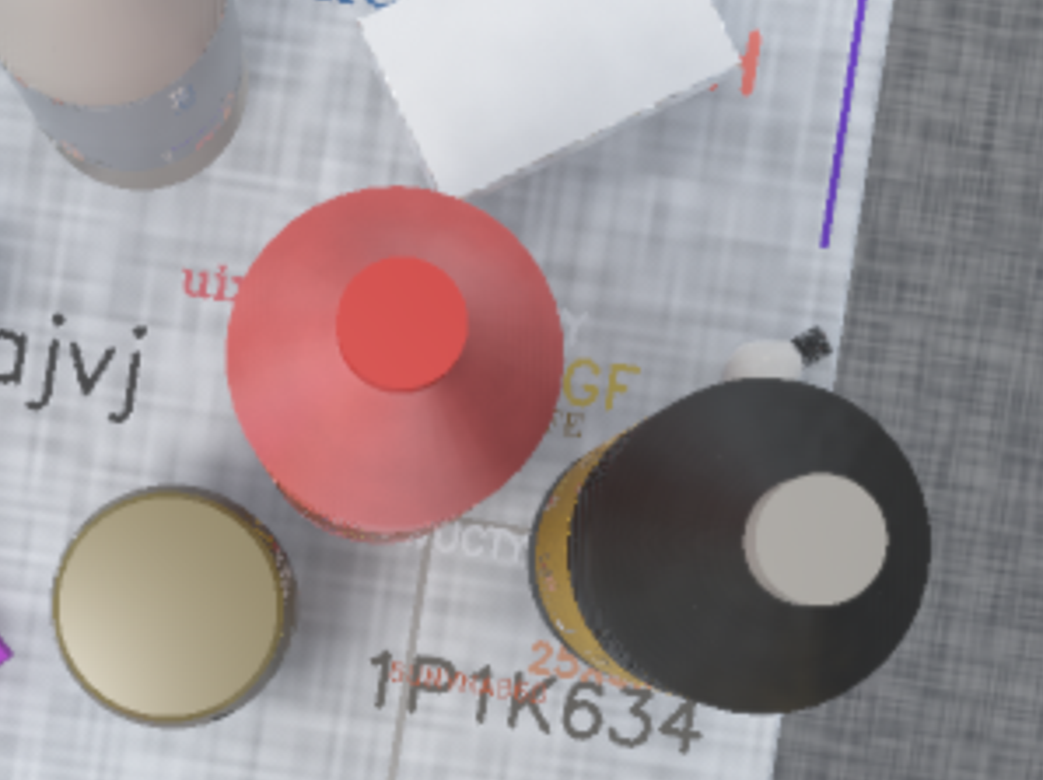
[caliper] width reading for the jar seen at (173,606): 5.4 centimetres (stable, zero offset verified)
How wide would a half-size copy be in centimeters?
2.7 centimetres
